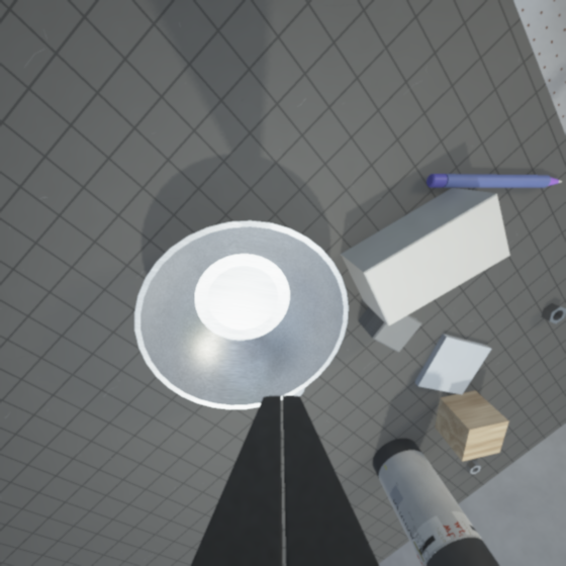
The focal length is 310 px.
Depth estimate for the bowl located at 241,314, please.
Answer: 23.1 cm
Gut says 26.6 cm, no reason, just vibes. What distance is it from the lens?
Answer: 23.1 cm
